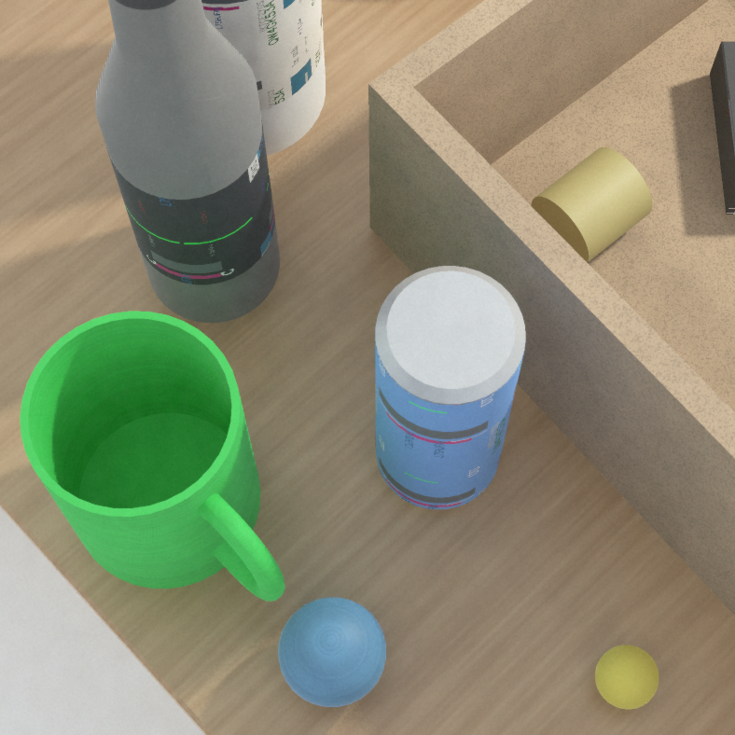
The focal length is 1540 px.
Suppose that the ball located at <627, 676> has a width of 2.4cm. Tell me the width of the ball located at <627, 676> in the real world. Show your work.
Physical size ~ 2.4 cm (as stated)
There's nothing to calculate: the width is 2.4 cm.
